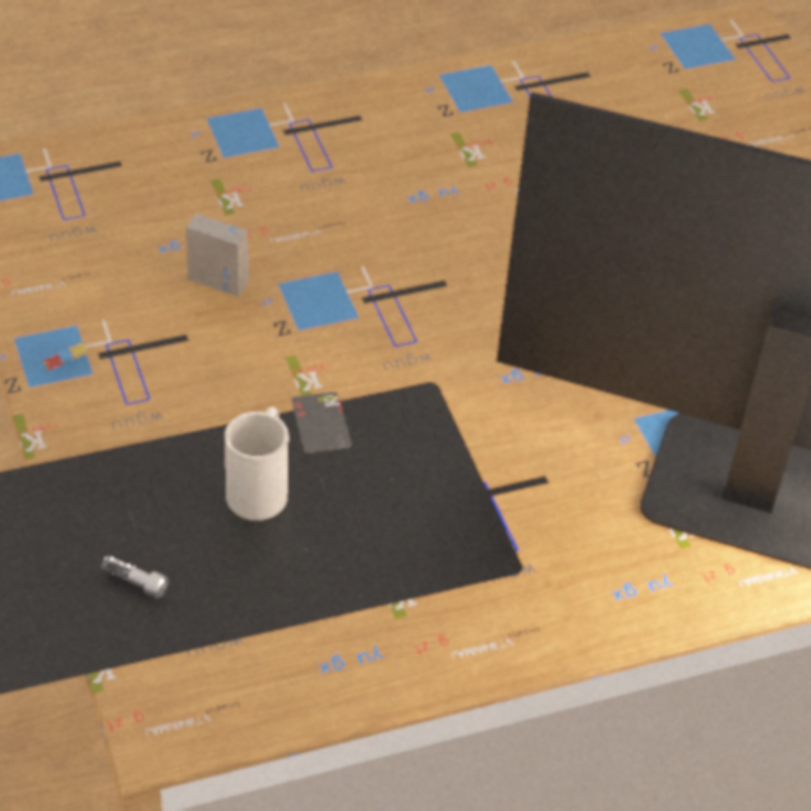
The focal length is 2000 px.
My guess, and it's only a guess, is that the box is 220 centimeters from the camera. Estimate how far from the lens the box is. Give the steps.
Physical size ≈ 7.7 cm
Edge pixels: (186, 245), (247, 265)
Size in pixels = √((247 - 186)² + (265 - 245)²) = 64 px
Distance from the camera = focal length × physical size / size in pixels = 2000 × 7.7 / 64 = 240.6 cm
